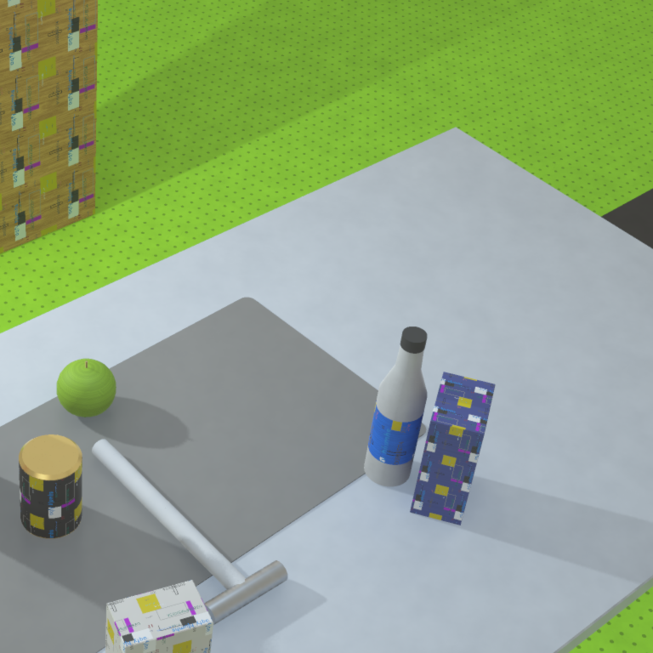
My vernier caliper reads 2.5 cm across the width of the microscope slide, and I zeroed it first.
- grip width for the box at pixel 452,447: 6 cm
